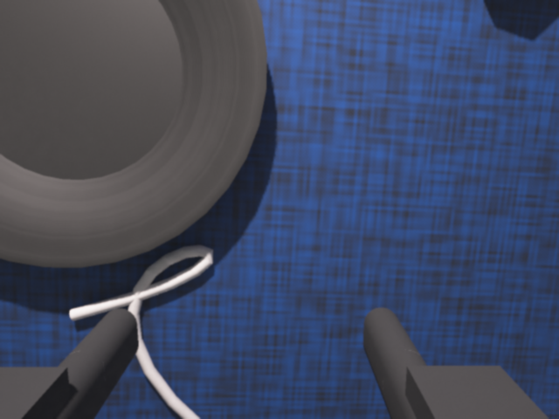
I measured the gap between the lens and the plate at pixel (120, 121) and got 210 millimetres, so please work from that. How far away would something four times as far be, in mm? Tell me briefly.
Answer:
It works out to 840 millimetres.
